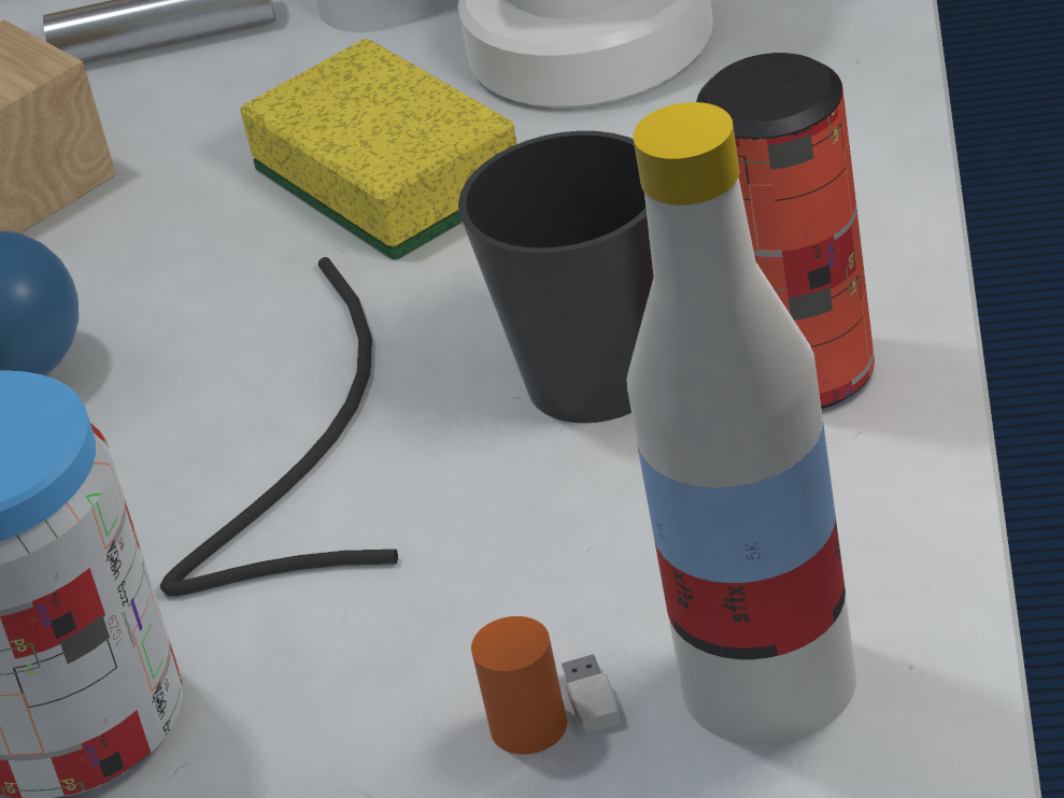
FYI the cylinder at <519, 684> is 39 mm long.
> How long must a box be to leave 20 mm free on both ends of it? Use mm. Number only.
79
